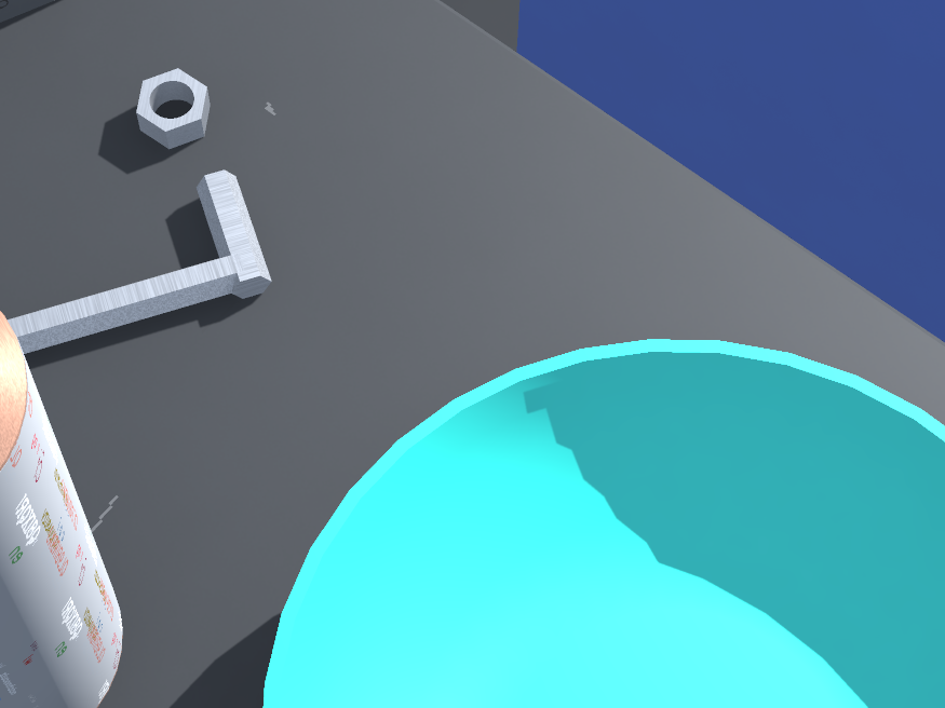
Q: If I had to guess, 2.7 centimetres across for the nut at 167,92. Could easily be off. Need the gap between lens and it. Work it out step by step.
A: Physical size: about 1.8 cm
Edges: (138, 121), (207, 96)
Size in pixels = sqrt((207 - 138)^2 + (121 - 96)^2) = 73 px
Focal length: about 2170 px
Depth = focal length * physical size / size in pixels = 2170 * 1.8 / 73 = 53.5 cm
